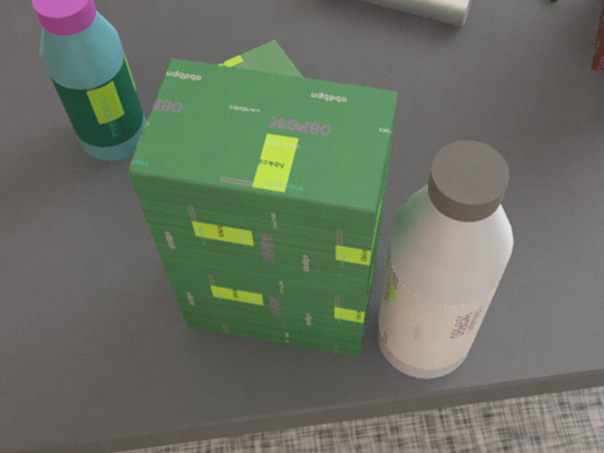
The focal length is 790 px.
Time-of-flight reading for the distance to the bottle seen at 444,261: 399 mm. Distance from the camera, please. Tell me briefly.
The range from the camera to the bottle seen at 444,261 is 399 mm.
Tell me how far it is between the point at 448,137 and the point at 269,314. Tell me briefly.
Taking depth into account, the point at 448,137 and the point at 269,314 are 226 mm apart.
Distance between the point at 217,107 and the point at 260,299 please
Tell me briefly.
As the crow flies, the point at 217,107 to the point at 260,299 is 135 mm.
